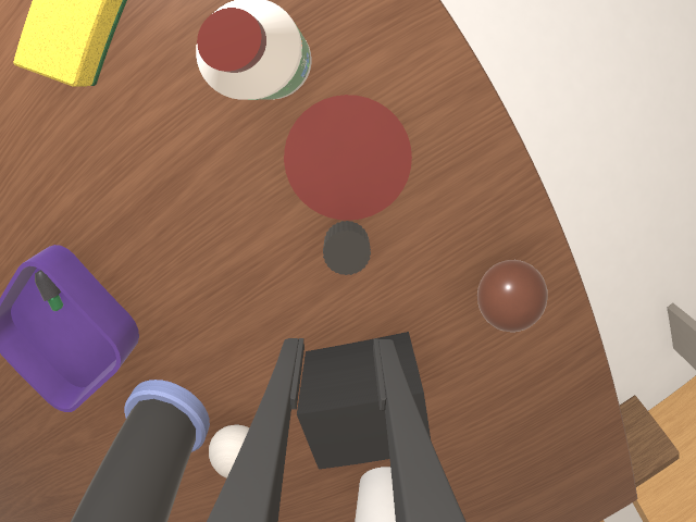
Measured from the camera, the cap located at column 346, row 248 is 12 inches away.
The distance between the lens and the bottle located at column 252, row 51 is 6.6 inches.
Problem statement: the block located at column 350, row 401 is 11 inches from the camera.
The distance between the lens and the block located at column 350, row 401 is 11 inches.
